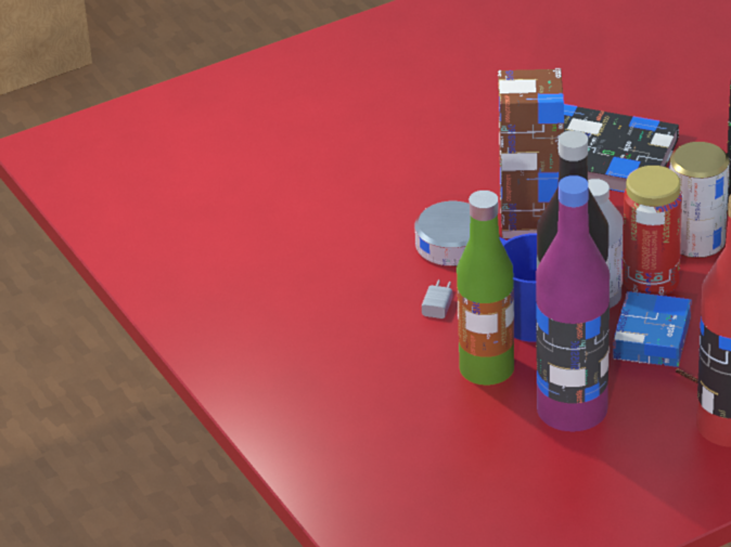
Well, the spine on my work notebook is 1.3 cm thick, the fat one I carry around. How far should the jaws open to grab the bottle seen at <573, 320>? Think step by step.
Depth: about 302.4 cm
Endpoints: (536, 303), (608, 303)
Apparent span = 608 - 536 = 72 px
Focal length: about 2930 px
Physical span = depth * apparent span / focal length = 302.4 * 72 / 2930 = 7.4 cm
